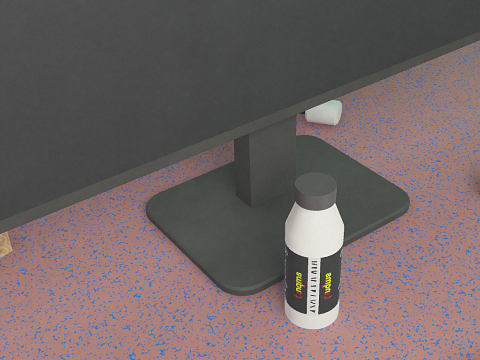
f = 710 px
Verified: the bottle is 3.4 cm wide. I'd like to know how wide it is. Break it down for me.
Actual size = 3.4 cm (from the question)
Answer: 3.4 cm
